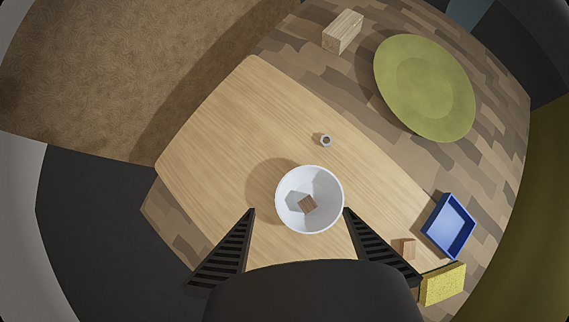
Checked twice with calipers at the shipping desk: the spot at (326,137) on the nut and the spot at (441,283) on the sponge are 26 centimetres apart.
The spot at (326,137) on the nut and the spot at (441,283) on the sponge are 26 centimetres apart.
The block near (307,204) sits 22 centimetres from the camera.
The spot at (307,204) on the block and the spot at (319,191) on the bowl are 3 centimetres apart.
